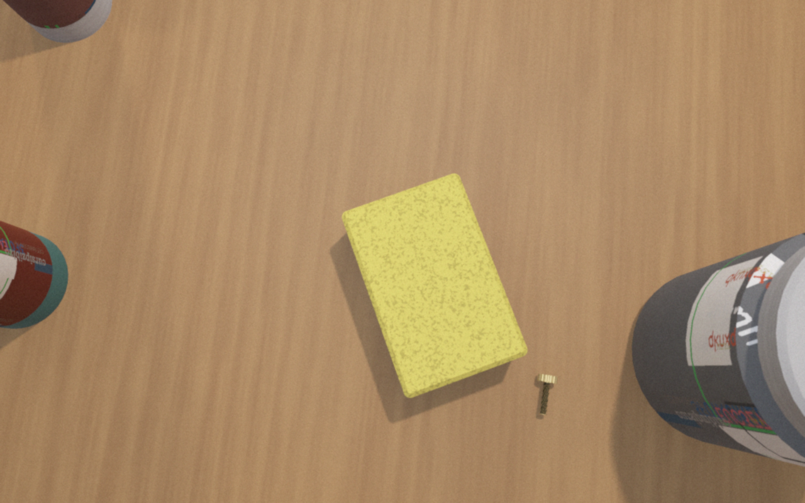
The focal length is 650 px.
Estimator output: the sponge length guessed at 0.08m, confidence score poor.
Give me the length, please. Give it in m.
0.089

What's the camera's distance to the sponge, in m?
0.29

